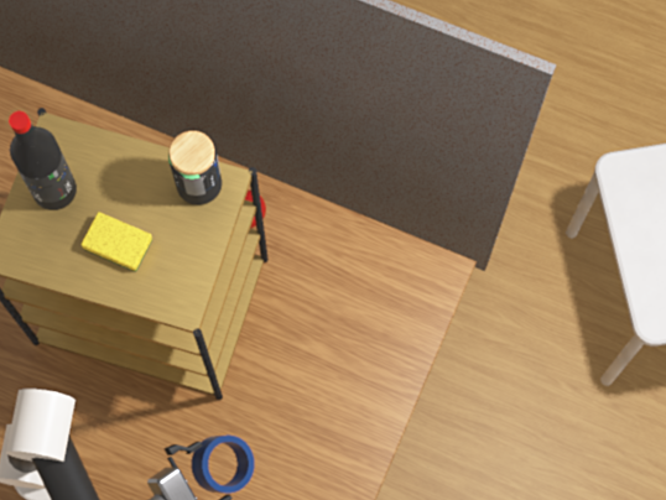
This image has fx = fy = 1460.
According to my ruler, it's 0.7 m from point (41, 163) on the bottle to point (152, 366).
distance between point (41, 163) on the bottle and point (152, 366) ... 0.7 m.
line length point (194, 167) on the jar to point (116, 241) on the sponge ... 0.2 m.
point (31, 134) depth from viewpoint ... 2.2 m.
